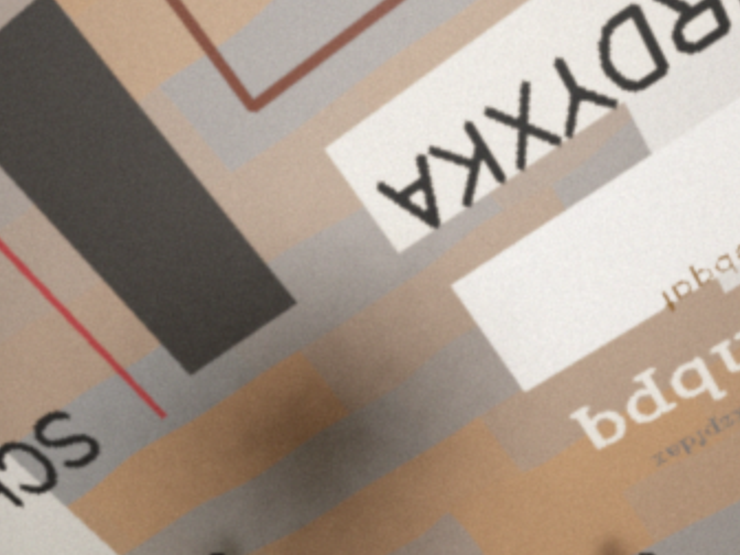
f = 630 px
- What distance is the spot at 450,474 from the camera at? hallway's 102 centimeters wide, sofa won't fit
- approx. 14.9 centimeters
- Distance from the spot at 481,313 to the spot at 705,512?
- approx. 8 centimeters
